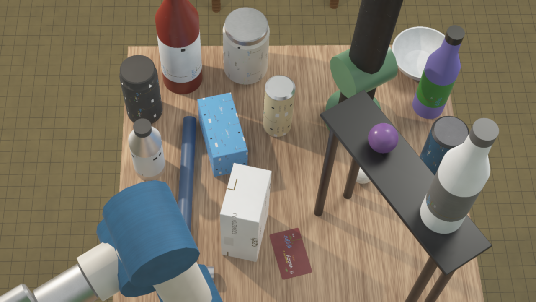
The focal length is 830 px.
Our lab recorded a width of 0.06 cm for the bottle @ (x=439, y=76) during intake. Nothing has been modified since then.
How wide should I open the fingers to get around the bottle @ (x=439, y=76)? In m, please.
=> 0.06 cm can't be right. It looks like about 0.06 meters.
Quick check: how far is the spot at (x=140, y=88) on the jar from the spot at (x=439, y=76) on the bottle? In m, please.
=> About 0.52 meters.
